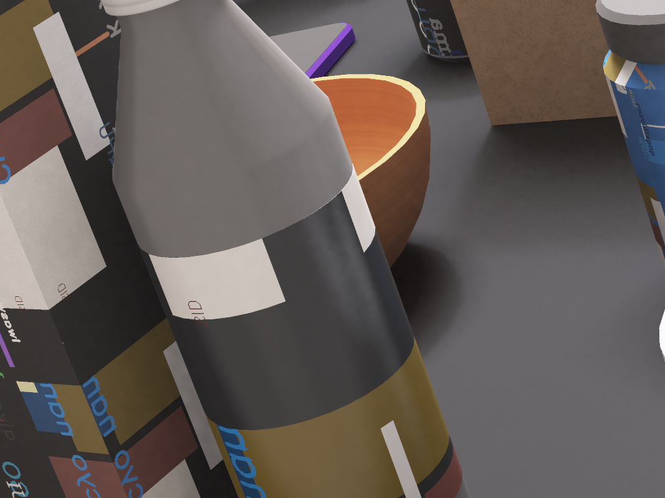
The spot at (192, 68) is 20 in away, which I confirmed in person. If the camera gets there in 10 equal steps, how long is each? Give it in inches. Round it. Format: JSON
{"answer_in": 2}

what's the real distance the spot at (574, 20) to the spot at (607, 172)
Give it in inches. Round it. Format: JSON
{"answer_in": 2}

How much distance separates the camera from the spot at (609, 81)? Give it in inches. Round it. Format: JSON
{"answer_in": 24}

